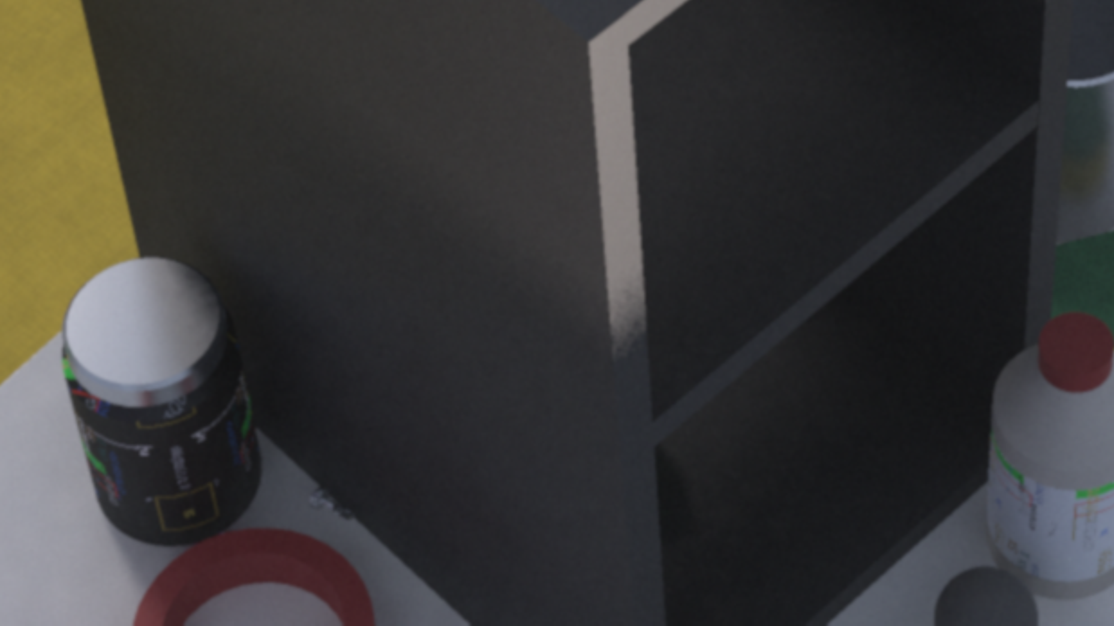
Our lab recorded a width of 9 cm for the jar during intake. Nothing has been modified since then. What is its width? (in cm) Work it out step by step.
Physical size ≈ 9.0 cm (as stated)
No estimate is needed, so the answer is 9.0 cm.
